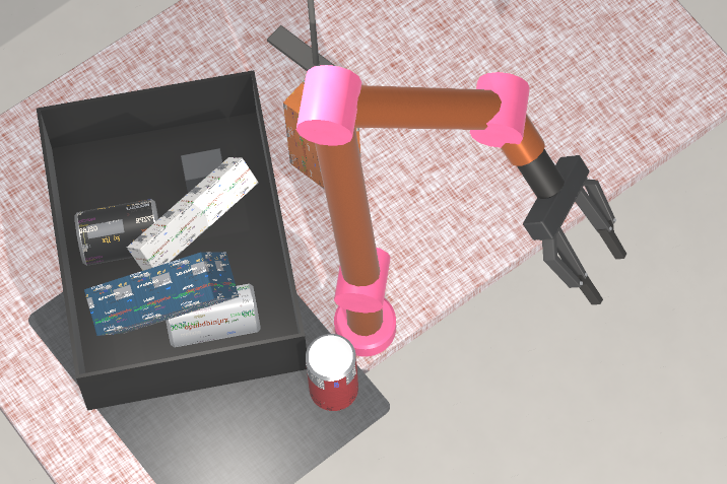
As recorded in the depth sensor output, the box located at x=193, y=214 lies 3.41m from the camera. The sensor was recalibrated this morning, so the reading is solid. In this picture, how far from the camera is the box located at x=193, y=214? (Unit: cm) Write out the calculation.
Distance from the camera = 341.0 cm, as given
Answer: 341.0 cm
